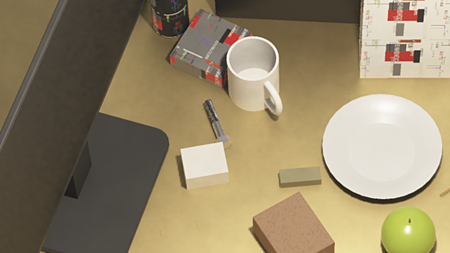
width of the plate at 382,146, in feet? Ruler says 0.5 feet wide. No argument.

0.5 feet

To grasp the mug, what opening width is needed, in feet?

about 0.2 feet

